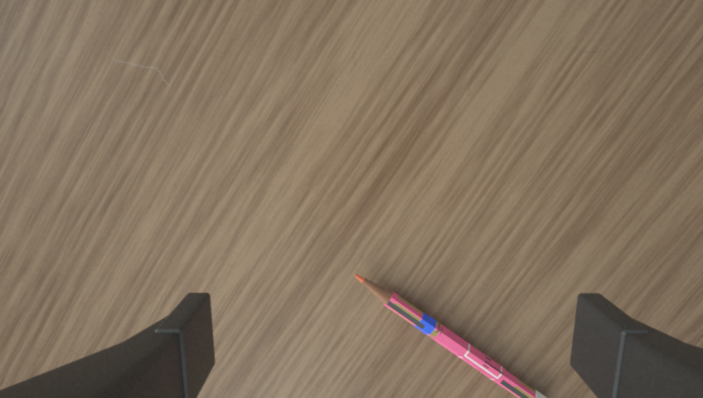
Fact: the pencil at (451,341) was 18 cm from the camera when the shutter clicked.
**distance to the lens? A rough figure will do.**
18 cm

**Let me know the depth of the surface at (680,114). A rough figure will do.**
17 cm

